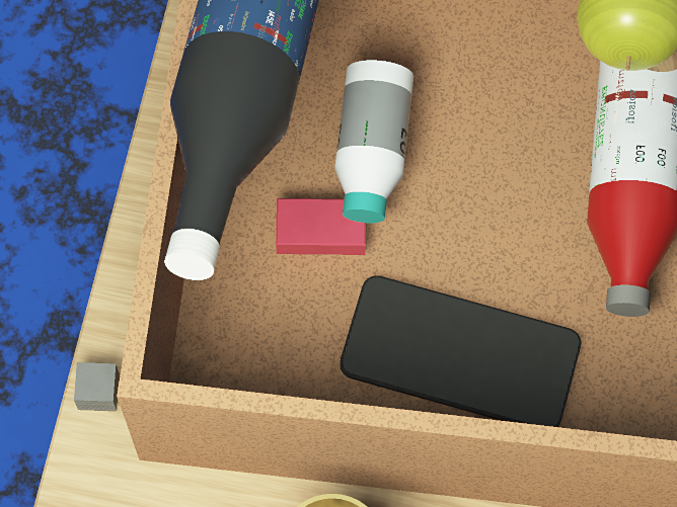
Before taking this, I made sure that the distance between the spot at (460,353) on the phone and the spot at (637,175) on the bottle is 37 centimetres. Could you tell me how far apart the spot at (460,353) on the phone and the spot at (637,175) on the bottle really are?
Straight line: 37 centimetres.

